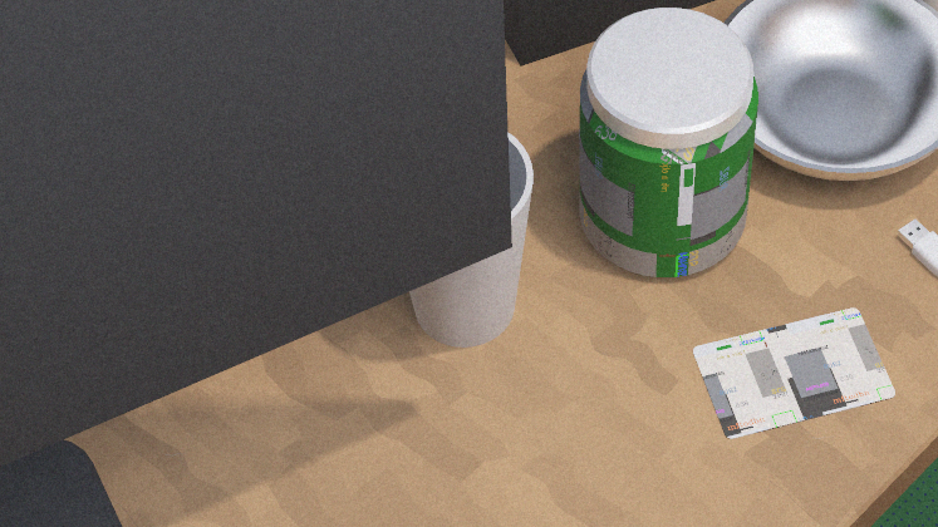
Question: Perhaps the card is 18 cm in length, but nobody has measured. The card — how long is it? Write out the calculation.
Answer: Depth ≈ 107.0 cm
Endpoints: (710, 393), (875, 351)
Span in pixels = √((875 - 710)² + (393 - 351)²) = 170 px
Focal length ≈ 2220 px
True span = depth × span in pixels / focal length = 107.0 × 170 / 2220 = 8.2 cm
